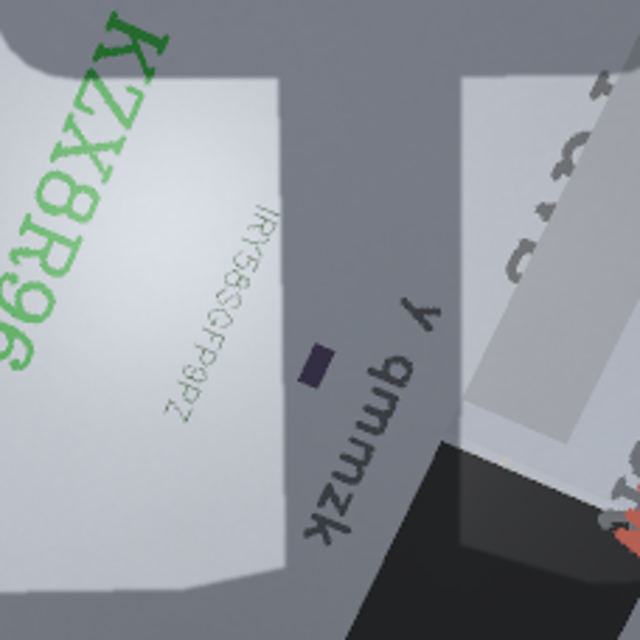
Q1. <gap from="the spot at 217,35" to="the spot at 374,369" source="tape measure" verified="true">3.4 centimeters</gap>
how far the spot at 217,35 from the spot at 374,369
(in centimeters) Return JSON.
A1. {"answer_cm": 3.4}

